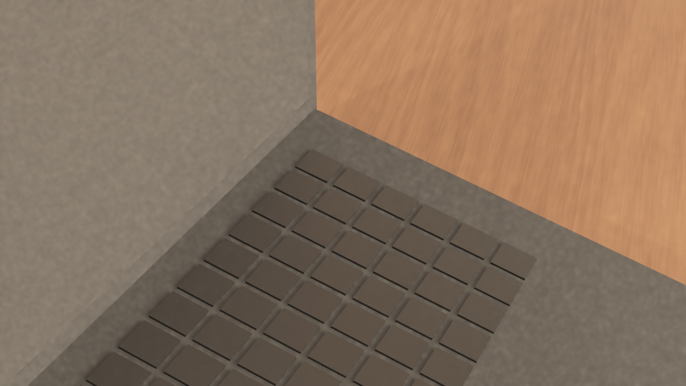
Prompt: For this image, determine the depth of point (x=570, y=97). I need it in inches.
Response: 24.7 in

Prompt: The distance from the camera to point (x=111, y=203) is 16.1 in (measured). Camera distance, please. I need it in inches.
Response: 16.1 in

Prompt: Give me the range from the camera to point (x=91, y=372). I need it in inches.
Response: 15.8 in

